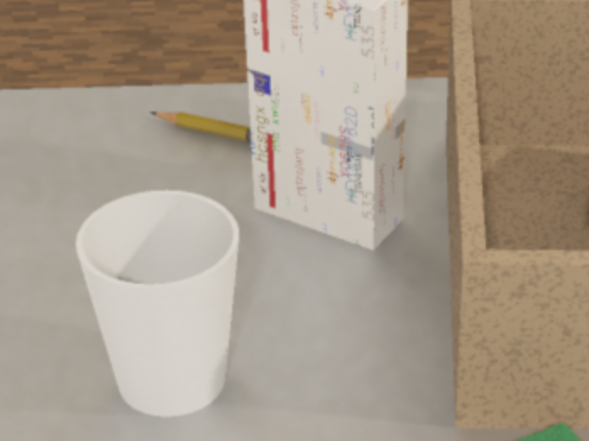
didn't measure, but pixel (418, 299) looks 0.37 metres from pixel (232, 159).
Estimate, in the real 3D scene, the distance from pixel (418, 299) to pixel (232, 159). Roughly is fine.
0.2 metres
